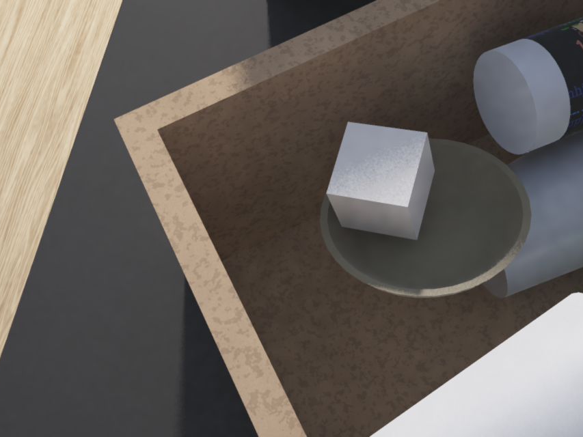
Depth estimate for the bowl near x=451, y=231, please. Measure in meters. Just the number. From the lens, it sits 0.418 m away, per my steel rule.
0.418
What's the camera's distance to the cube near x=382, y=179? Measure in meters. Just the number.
0.38
